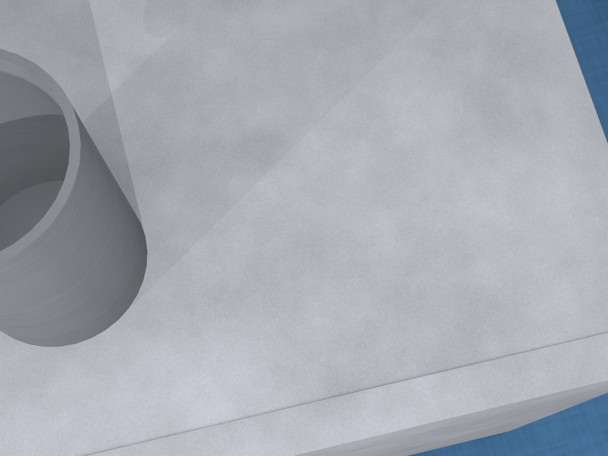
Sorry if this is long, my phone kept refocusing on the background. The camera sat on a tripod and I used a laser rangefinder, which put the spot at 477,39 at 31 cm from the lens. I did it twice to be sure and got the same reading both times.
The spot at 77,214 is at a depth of 20.8 cm.
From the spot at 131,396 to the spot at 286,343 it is 5.1 cm.
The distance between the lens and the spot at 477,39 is 31 cm.
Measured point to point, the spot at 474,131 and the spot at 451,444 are 26.4 cm apart.
